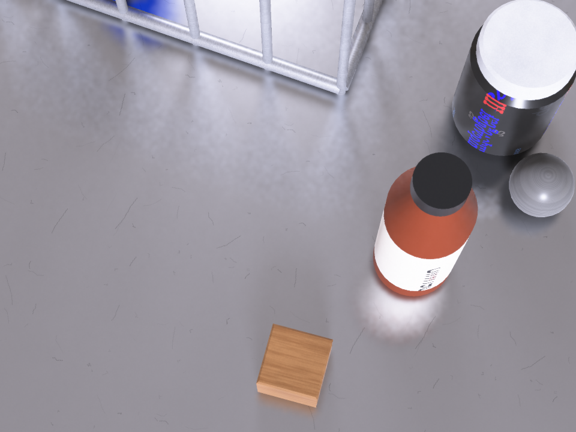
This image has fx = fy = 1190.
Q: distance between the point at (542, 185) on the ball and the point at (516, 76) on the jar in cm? 8.4 centimeters.
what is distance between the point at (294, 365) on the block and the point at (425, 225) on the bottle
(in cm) 12.8 centimeters.
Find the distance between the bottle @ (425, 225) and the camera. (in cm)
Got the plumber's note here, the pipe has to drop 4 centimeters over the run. 61.5 centimeters.
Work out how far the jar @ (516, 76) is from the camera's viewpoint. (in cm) 66.2 centimeters.
